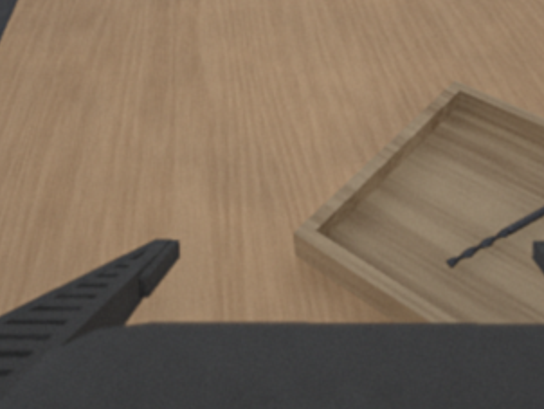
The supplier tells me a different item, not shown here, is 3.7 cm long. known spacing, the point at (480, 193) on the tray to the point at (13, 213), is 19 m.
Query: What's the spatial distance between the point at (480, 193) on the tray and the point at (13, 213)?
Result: About 19.2 cm, going by the photo. Is 19 m a typo?
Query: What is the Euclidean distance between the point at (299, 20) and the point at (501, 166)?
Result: ~16 cm
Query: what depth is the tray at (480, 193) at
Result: ~23.4 cm
